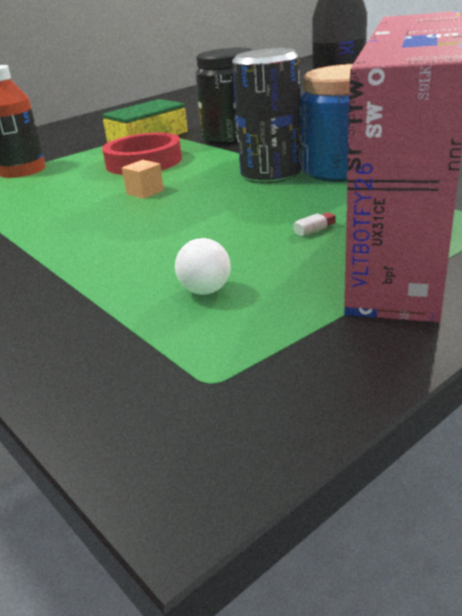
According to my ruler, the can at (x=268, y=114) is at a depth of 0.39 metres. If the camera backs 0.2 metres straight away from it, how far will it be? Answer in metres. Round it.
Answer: 0.59 metres
